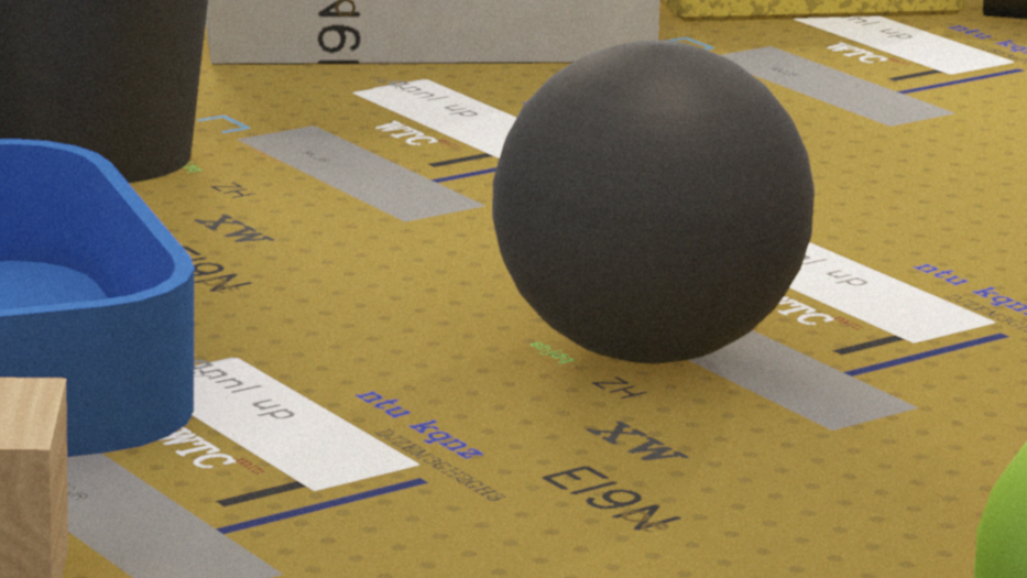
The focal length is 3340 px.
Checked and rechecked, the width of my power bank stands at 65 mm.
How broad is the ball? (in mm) Approx. 65 mm
